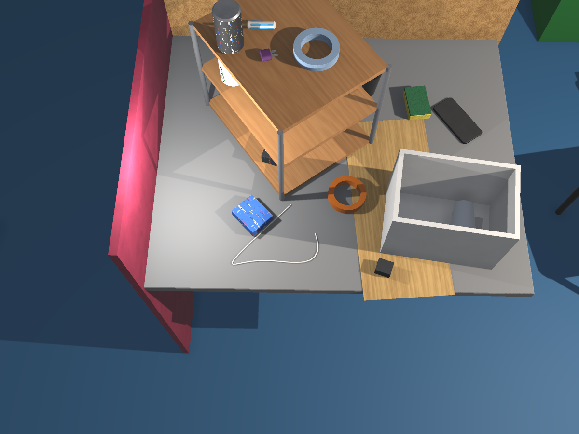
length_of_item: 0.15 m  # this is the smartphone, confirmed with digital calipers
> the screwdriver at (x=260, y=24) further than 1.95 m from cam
no
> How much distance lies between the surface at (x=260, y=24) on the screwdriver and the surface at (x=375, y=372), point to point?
1.42 m
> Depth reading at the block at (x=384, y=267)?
1.64 m
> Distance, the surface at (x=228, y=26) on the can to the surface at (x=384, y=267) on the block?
0.72 m
